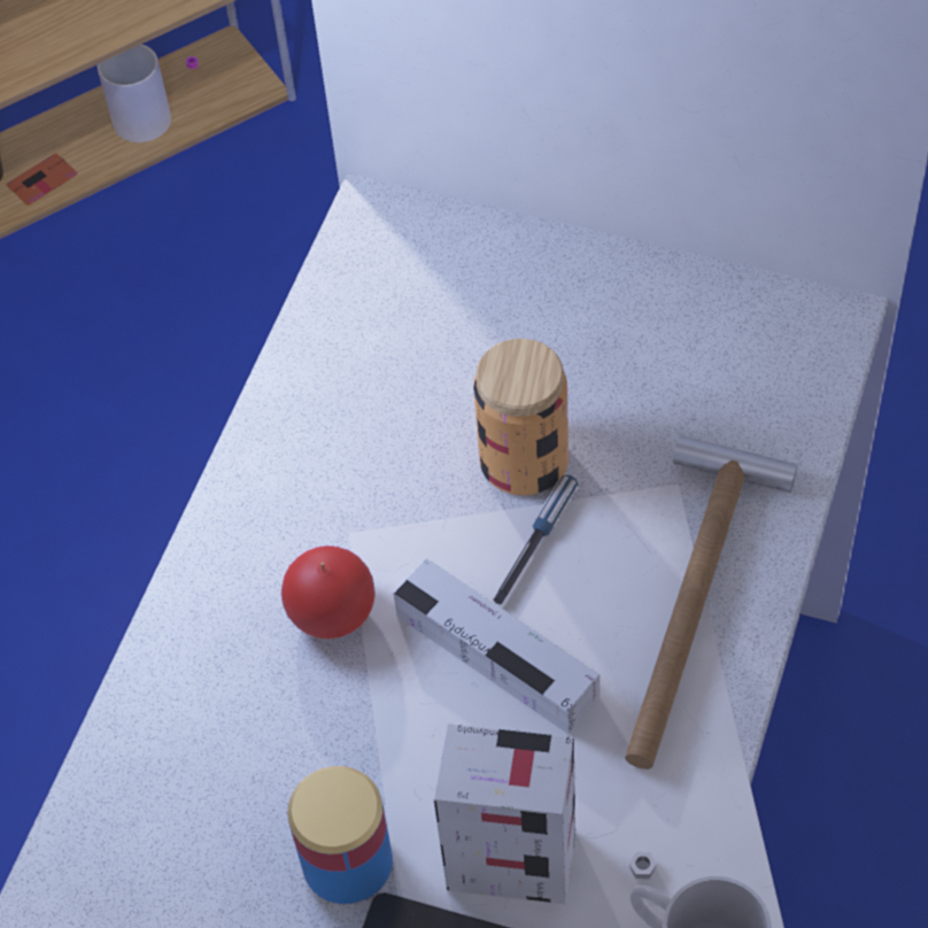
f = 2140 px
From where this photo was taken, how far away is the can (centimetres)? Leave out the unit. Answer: 164
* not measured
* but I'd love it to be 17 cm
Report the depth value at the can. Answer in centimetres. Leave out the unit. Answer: 164
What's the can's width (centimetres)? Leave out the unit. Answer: 7
